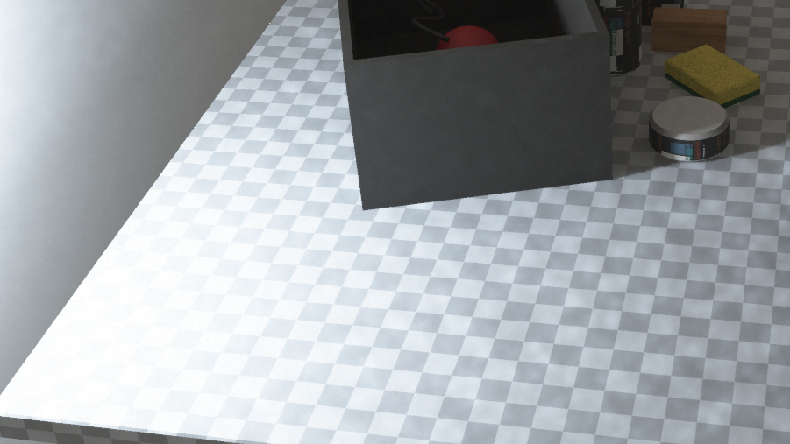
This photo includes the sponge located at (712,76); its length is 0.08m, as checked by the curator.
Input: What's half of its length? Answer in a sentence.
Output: That would be 0.04m.
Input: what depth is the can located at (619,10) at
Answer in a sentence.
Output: The depth is 1.3m.
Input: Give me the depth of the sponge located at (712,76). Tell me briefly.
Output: 1.29m.
